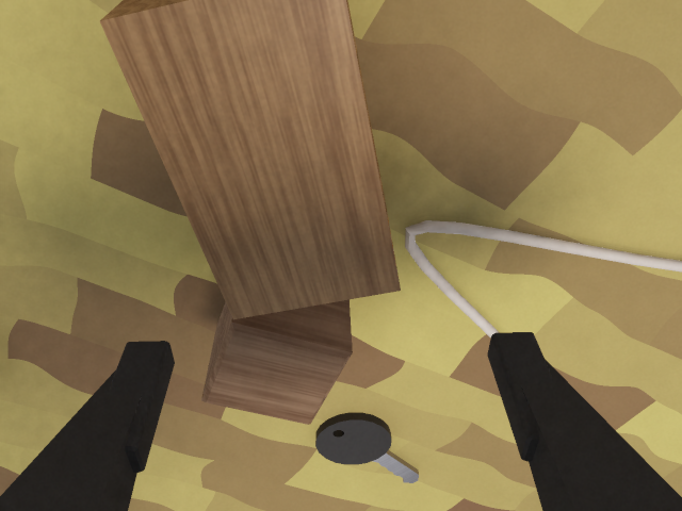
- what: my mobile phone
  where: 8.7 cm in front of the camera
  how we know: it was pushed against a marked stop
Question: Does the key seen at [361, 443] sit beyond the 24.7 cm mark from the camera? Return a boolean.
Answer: false

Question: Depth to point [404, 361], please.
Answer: around 18 cm

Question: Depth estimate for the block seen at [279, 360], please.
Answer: around 13.5 cm

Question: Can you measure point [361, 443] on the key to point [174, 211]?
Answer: around 11 cm

